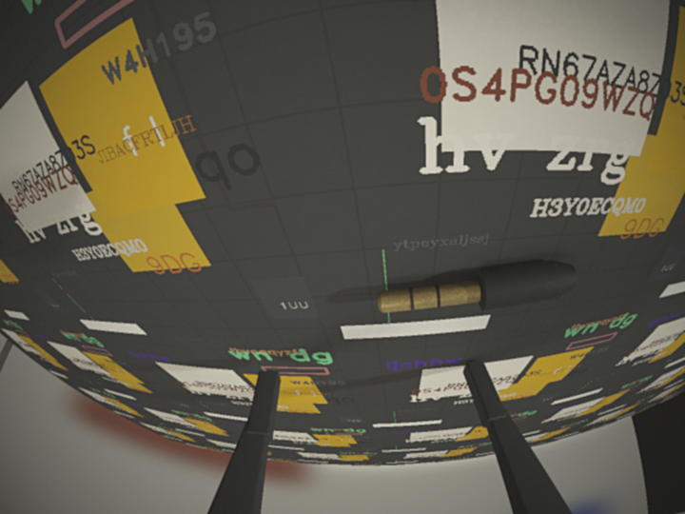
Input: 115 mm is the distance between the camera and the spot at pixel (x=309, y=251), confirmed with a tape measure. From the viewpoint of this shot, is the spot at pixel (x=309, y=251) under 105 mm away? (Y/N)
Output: N
